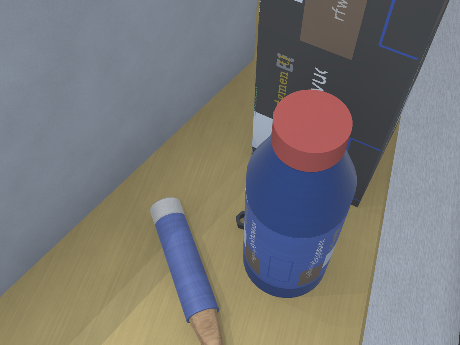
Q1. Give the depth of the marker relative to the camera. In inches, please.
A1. 11.8 in

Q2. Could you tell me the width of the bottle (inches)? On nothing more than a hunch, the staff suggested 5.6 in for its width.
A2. 1.8 in

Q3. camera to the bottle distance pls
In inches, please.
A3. 8.8 in

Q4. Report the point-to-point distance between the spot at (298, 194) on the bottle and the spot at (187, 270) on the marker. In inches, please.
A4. 4 in

